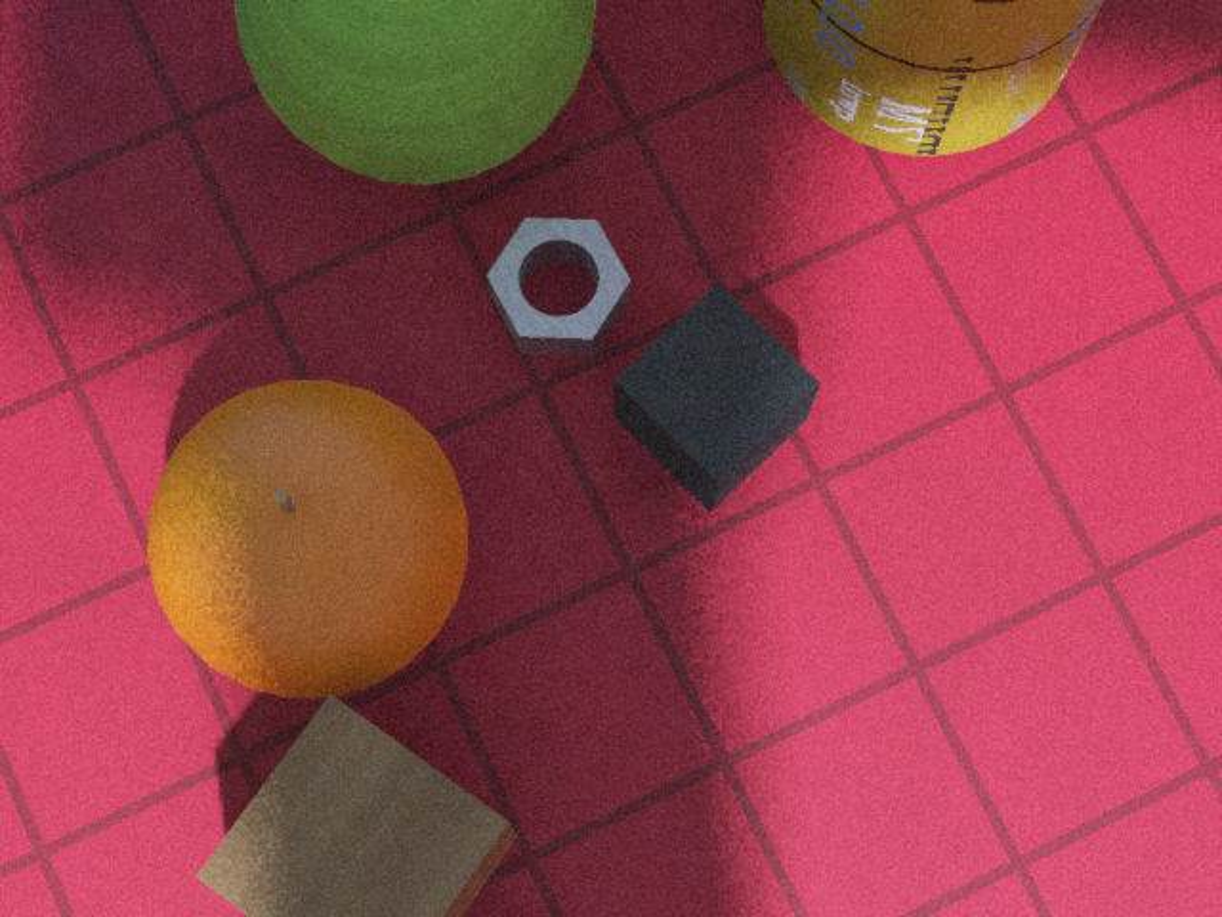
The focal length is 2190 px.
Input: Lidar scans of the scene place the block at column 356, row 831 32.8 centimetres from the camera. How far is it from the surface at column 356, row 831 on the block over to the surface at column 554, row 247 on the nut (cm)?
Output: about 10.8 centimetres
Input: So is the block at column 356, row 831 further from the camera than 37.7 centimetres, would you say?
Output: no
